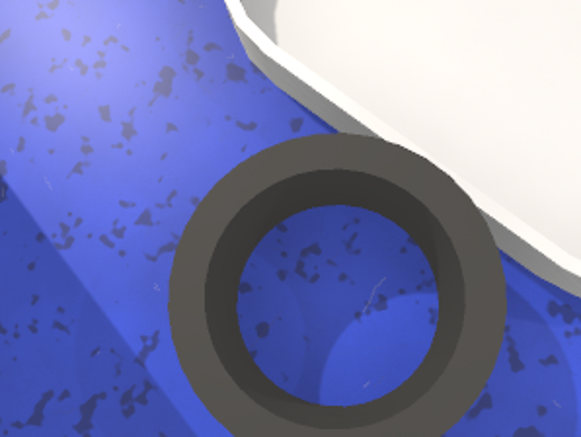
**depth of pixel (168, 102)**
It's roughly 22.9cm from the lens.

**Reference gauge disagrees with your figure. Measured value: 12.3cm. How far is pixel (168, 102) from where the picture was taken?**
No need to estimate: it's 12.3cm.

